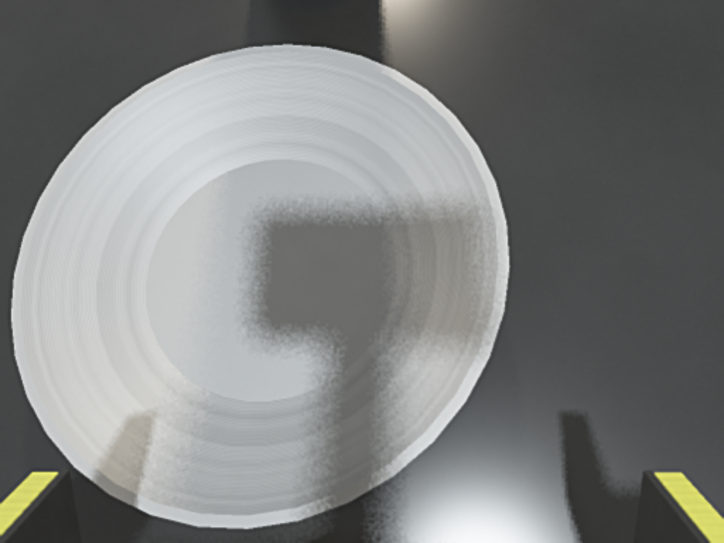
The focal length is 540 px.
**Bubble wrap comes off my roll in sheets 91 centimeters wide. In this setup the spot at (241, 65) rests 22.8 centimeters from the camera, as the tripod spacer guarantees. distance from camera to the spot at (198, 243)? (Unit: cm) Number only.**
22.7

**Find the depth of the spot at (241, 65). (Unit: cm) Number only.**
22.8

